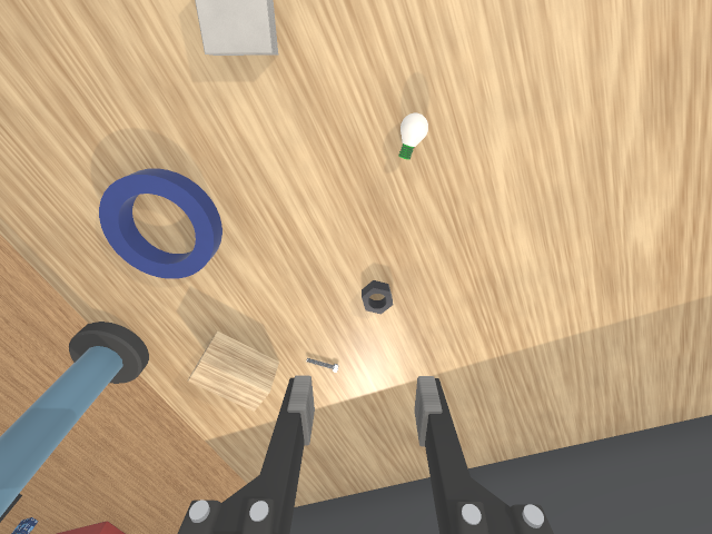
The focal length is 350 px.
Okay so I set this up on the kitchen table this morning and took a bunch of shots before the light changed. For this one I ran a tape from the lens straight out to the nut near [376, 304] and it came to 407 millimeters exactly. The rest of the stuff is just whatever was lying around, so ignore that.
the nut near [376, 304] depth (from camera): 407 millimeters.
